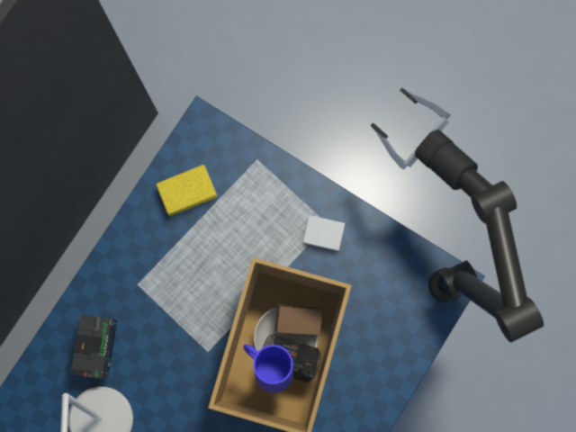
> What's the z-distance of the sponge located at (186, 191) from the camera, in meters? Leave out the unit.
2.04
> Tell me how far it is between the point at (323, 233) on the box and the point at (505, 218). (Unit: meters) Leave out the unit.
0.52
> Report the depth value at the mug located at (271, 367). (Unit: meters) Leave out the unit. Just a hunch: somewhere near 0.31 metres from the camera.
1.88
